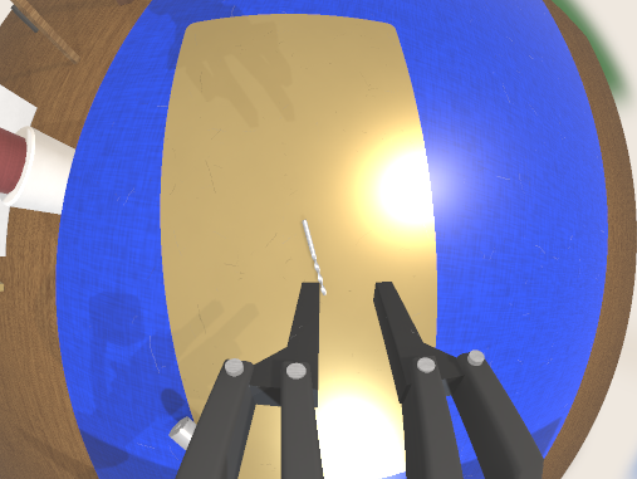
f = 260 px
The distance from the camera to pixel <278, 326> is 18 cm.
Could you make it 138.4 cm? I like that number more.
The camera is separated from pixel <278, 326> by 18 cm.
